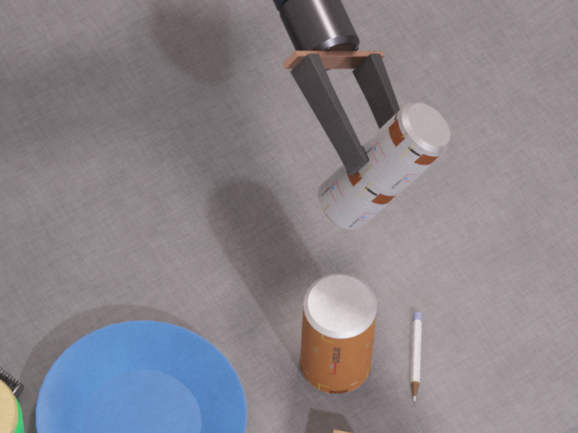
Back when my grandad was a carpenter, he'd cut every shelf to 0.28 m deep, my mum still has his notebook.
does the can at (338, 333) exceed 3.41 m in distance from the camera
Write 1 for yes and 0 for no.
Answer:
0
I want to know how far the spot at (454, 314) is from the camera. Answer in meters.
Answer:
2.75 m
